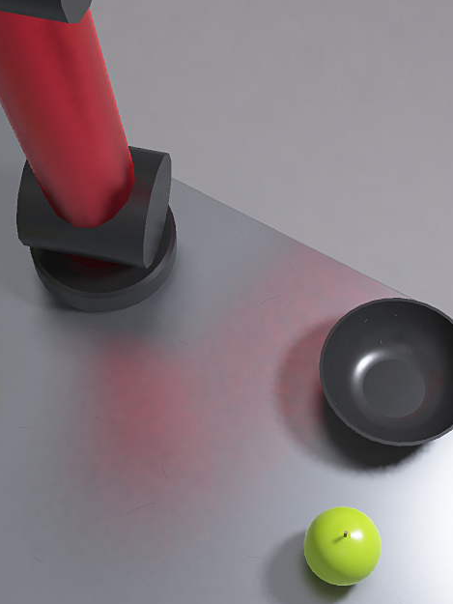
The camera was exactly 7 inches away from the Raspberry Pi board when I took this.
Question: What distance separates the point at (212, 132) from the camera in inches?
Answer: Roughly 84.7 inches.

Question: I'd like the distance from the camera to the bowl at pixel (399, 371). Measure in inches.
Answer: Roughly 45.9 inches.

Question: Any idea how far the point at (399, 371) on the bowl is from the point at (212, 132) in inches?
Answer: Roughly 41.6 inches.

